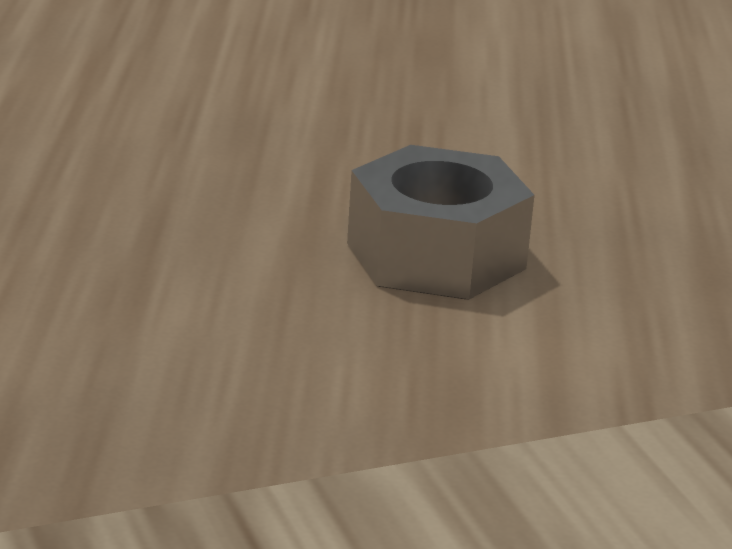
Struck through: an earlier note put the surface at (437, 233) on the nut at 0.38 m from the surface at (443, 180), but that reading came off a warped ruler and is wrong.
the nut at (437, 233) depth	0.295 m
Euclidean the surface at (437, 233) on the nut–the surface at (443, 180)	0.021 m
